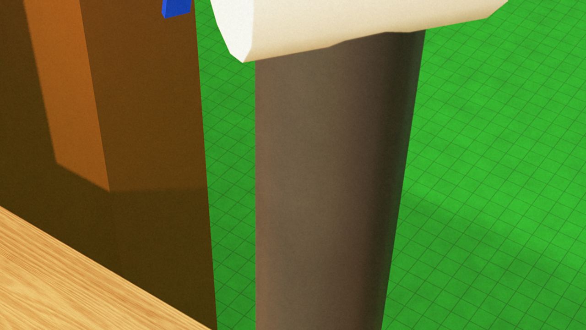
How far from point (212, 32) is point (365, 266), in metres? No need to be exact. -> 2.22 m.
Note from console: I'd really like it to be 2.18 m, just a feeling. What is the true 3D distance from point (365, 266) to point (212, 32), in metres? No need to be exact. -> 2.22 m.
